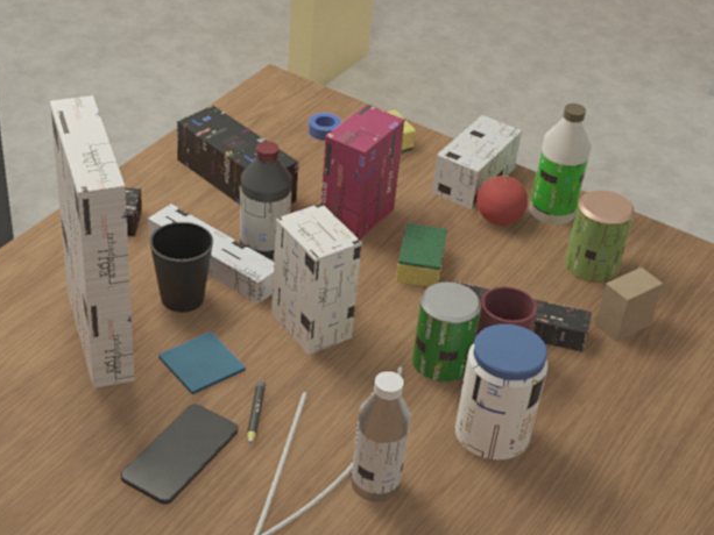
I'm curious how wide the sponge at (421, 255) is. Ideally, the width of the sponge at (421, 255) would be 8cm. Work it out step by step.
Depth ≈ 176.3 cm
Edge pixels: (401, 251), (442, 258)
Apparent span = √((442 - 401)² + (258 - 251)²) = 42 px
Focal length ≈ 1290 px
Real span = depth × apparent span / focal length = 176.3 × 42 / 1290 = 5.7 cm
